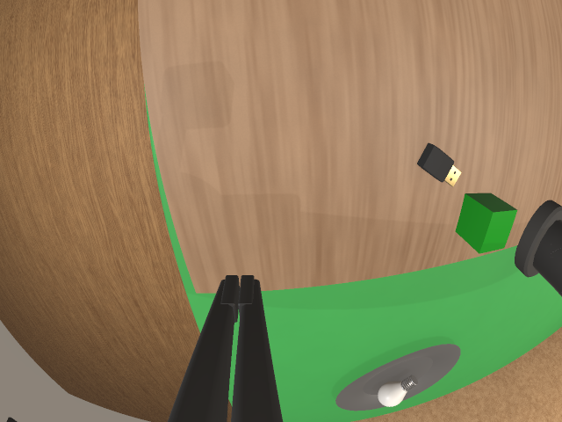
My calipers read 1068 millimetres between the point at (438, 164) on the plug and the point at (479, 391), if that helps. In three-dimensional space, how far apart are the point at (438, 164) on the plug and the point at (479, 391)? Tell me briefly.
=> According to the information above, 1068 millimetres.
